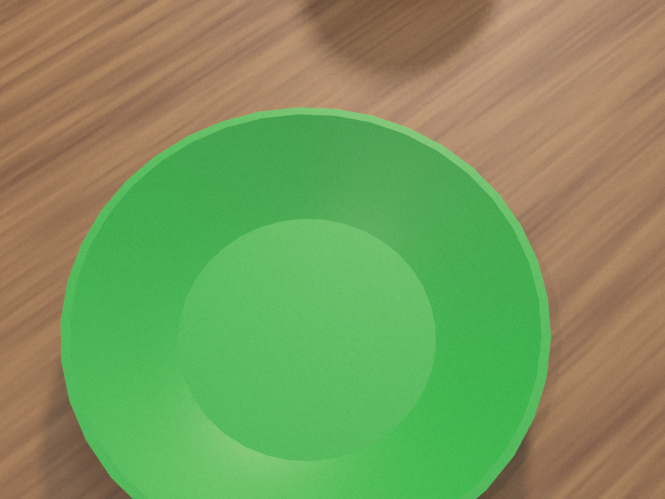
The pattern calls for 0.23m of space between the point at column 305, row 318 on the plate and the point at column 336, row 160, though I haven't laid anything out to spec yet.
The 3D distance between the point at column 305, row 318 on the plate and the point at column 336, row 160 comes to 0.059m.
